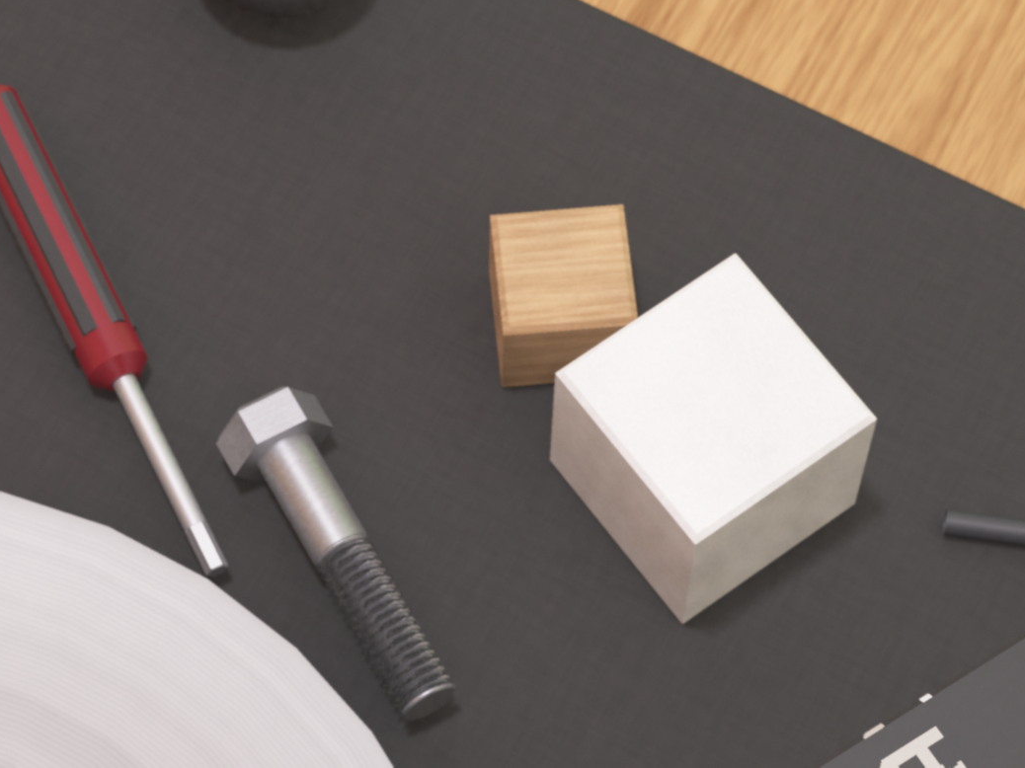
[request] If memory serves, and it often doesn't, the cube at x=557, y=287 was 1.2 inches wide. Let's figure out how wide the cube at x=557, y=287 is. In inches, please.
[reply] 1.1 inches
